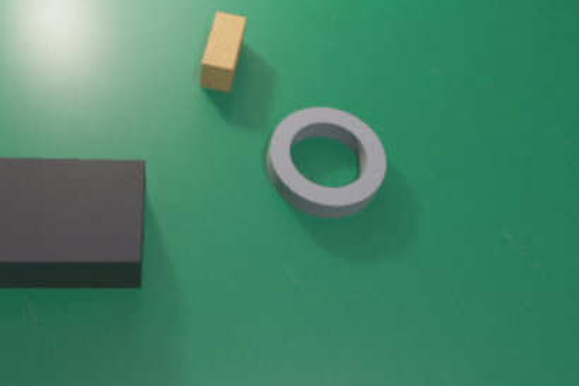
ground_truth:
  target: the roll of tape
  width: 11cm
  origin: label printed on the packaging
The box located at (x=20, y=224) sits 53cm from the camera.
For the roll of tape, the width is 11cm.
